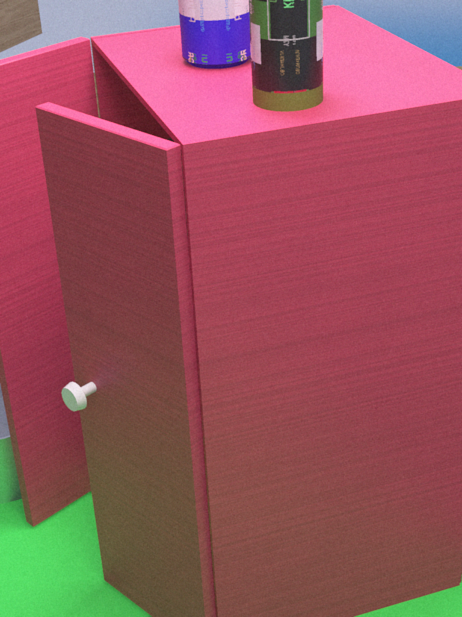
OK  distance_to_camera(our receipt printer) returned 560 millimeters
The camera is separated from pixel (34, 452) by 1168 millimeters.
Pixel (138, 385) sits 917 millimeters from the camera.
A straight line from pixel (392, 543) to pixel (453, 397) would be 172 millimeters long.
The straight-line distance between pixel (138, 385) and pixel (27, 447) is 296 millimeters.
